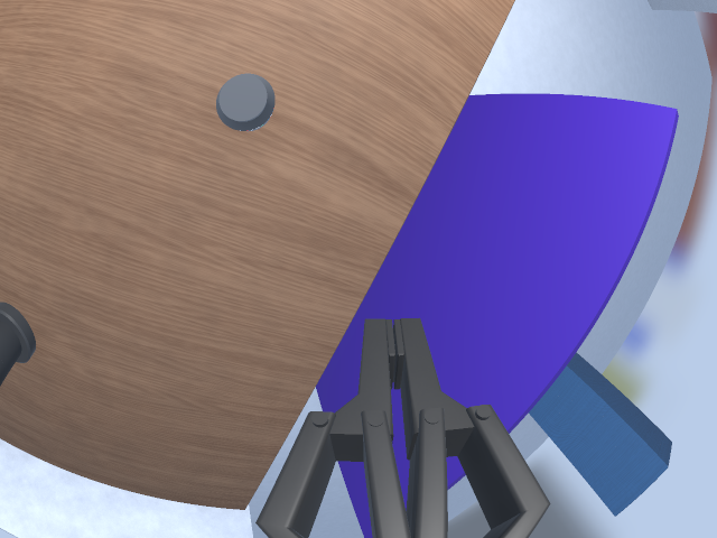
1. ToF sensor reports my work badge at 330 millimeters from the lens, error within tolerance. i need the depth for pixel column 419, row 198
about 891 millimeters
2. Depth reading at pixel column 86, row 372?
about 276 millimeters
